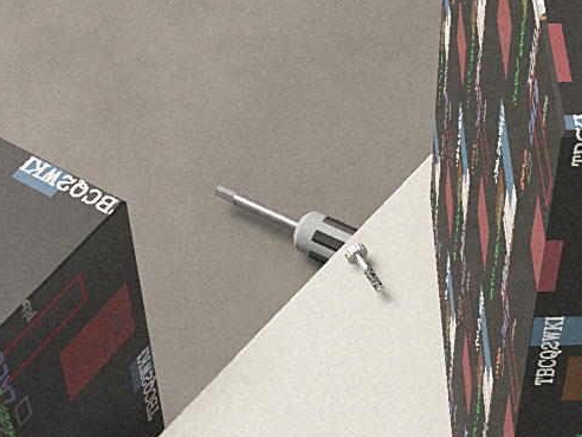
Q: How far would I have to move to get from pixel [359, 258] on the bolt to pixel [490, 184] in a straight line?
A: 15.3 cm
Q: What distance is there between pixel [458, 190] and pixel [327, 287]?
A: 8.9 cm
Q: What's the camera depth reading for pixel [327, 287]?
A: 46.9 cm
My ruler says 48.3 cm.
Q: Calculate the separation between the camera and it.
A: 48.3 cm
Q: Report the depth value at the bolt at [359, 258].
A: 48.4 cm
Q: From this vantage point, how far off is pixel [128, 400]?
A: 50.9 cm
